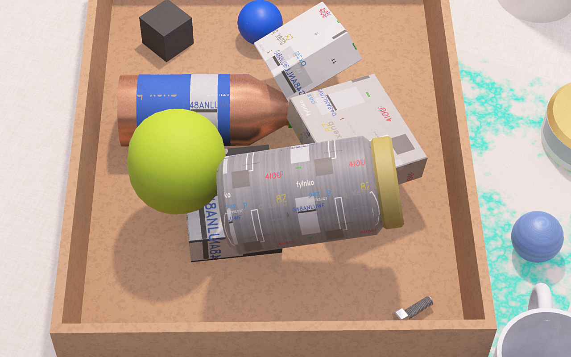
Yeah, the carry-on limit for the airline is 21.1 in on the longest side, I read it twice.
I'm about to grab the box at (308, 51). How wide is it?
2.6 in
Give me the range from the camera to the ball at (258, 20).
39.4 in
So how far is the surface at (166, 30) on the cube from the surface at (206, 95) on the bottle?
4.2 in
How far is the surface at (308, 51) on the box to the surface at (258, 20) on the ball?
4 in
